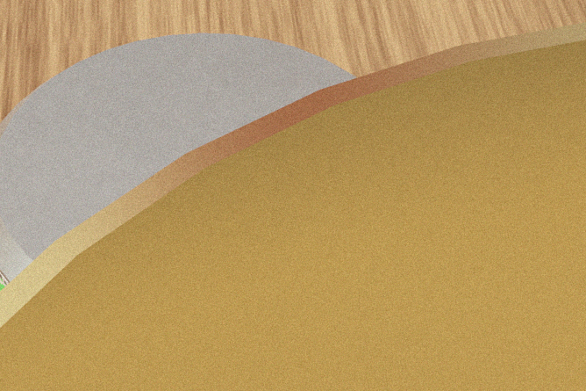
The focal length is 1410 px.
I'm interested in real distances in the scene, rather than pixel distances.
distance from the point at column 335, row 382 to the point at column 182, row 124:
0.099 meters.
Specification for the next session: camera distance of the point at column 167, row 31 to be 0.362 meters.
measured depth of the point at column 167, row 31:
0.348 meters.
